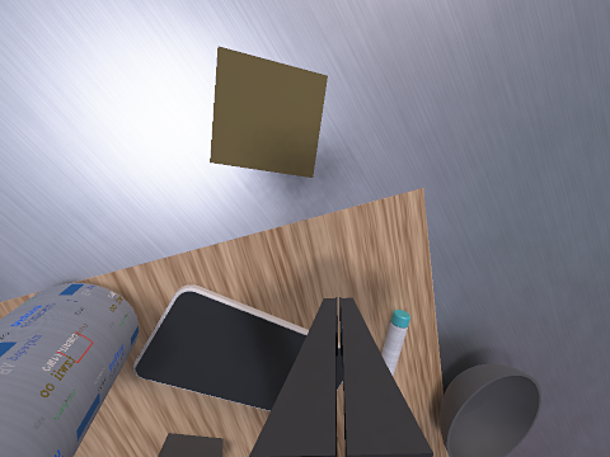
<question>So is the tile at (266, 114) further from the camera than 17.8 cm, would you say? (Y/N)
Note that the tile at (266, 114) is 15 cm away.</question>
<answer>N.</answer>
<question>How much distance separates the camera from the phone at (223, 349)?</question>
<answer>17.9 cm.</answer>
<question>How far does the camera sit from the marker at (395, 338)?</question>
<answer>19.6 cm.</answer>
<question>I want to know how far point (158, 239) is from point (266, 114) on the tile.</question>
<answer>I get 8.5 cm.</answer>
